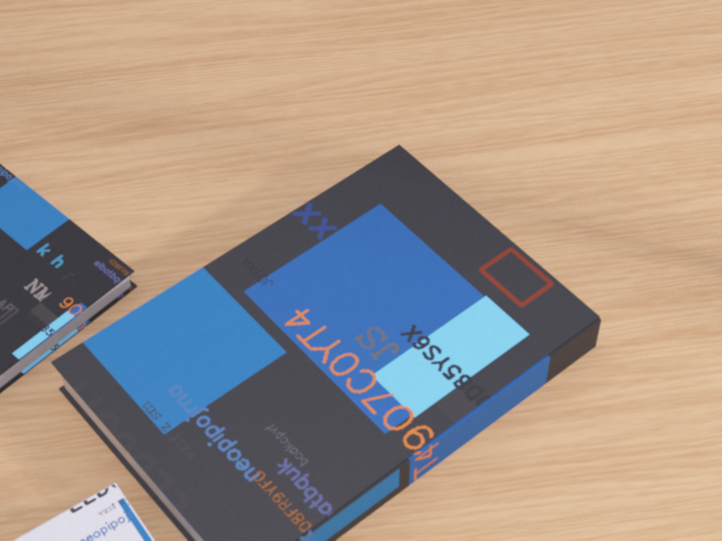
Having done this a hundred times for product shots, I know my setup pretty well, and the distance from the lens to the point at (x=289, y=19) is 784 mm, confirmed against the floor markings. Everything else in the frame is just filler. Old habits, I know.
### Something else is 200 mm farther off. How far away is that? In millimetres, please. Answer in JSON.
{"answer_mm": 984}

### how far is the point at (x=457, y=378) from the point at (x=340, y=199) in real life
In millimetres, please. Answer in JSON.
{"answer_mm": 110}

